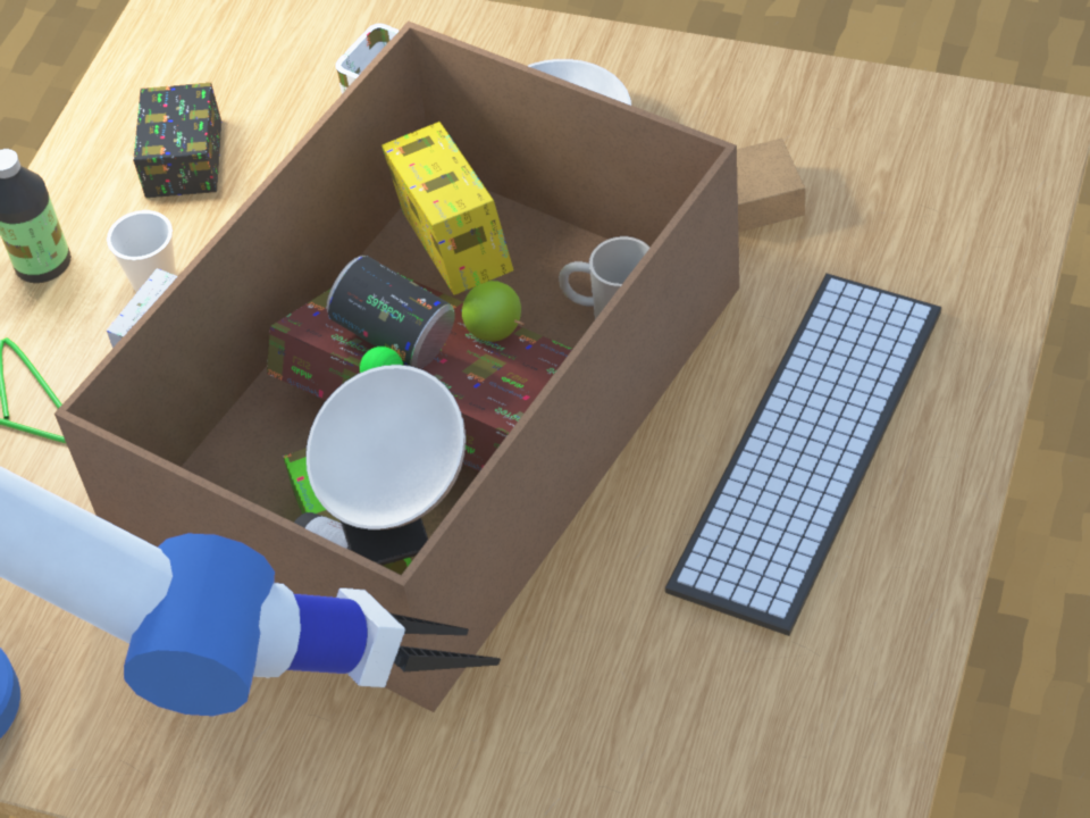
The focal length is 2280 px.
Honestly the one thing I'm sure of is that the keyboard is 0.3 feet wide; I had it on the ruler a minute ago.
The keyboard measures 0.3 feet across.
